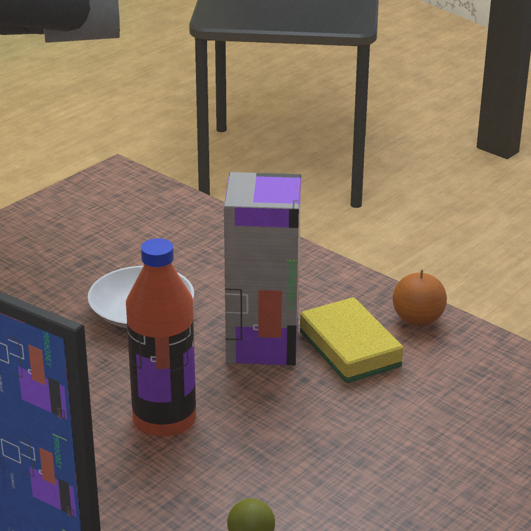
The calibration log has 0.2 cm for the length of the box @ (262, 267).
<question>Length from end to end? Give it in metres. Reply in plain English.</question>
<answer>Roughly 0.2 meters. The 0.2 cm figure must have the wrong number or unit.</answer>
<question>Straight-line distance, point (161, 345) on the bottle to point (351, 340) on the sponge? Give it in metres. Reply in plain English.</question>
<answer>Estimated: 0.24 meters.</answer>
